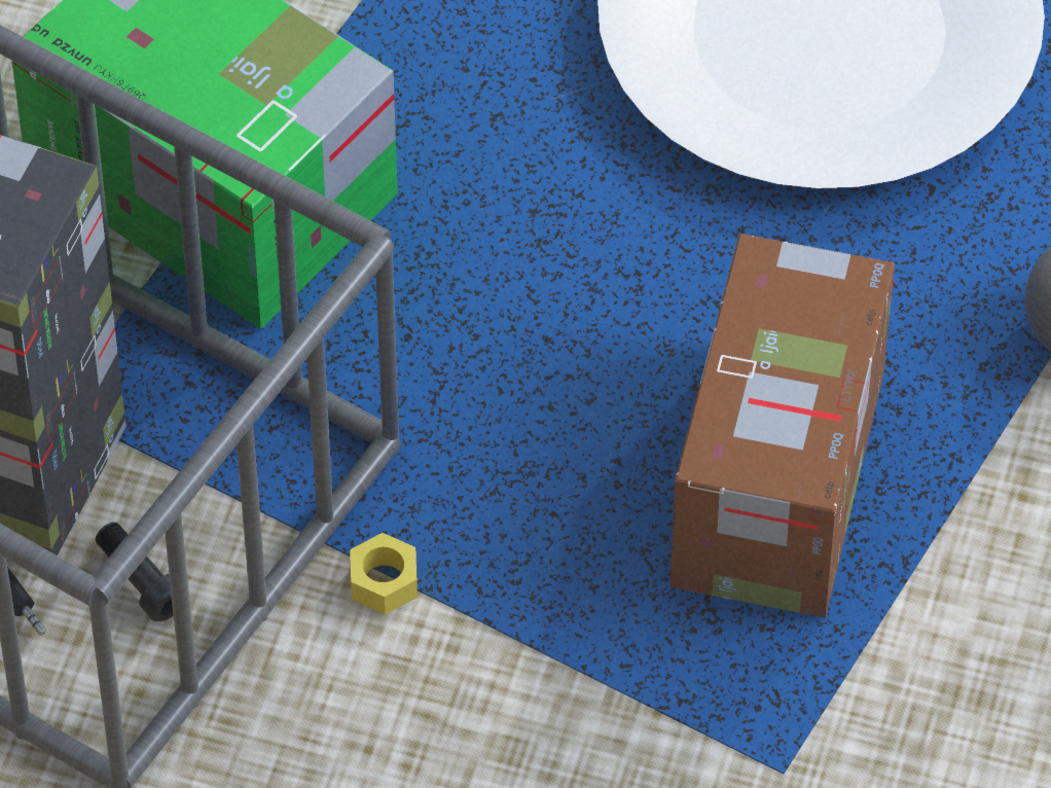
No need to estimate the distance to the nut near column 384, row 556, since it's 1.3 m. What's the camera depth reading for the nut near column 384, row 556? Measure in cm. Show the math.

Depth ≈ 130.0 cm (from the question)
No estimate is needed, so the answer is 130.0 cm.
